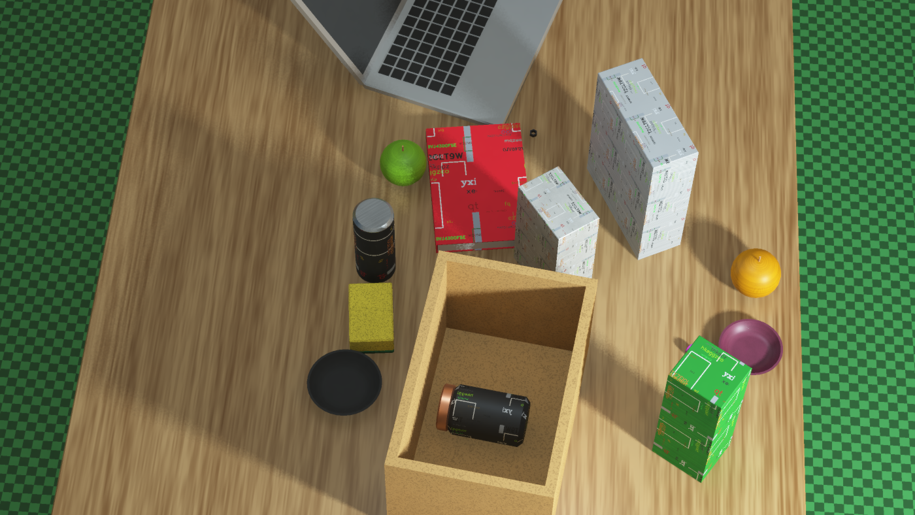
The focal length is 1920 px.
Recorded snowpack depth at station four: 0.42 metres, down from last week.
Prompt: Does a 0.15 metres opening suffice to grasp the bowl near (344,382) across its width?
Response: Yes

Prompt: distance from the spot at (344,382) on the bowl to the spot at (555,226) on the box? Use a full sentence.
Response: The distance from the spot at (344,382) on the bowl to the spot at (555,226) on the box is 0.34 metres.

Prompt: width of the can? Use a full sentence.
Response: The physical width of the can comes out to 0.05 metres.

